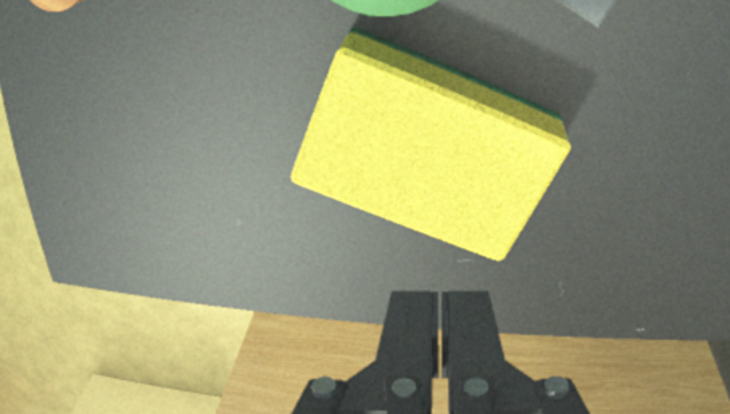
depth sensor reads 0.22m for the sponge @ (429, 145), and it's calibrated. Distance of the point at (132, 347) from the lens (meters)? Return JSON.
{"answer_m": 1.521}
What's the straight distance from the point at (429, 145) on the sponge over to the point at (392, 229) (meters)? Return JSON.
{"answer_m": 0.064}
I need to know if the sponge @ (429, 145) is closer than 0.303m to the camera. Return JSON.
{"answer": true}
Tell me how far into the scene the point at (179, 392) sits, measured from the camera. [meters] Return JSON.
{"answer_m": 1.572}
